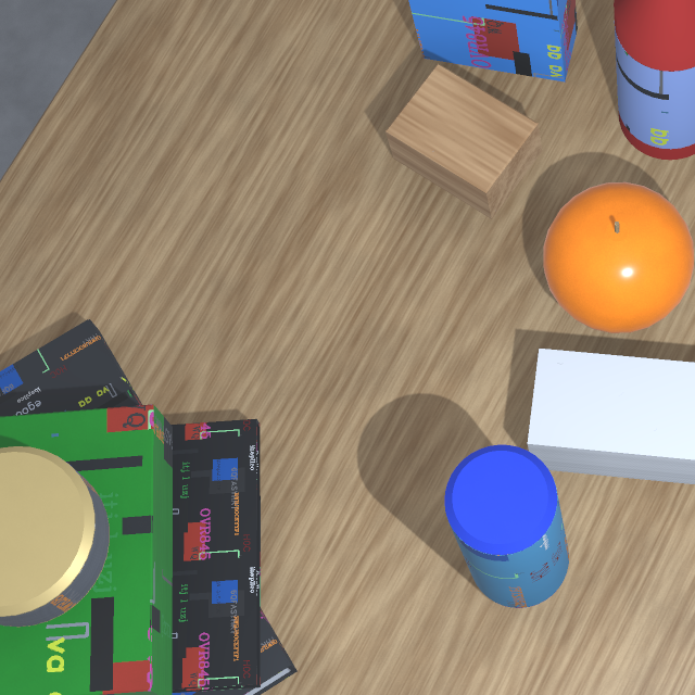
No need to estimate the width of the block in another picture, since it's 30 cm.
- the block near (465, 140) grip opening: 7.7 cm
